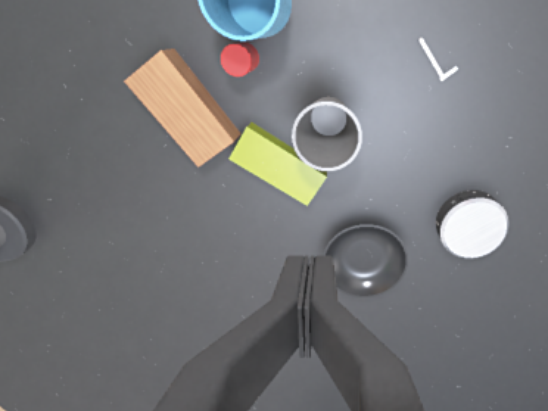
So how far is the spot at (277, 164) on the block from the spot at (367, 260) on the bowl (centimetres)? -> 18.3cm
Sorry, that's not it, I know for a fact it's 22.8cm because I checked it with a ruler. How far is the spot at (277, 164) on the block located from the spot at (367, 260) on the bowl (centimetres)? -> 22.8cm
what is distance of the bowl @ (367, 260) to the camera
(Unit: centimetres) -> 65.3cm
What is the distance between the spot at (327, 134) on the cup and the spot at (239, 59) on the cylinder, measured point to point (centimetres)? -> 15.8cm
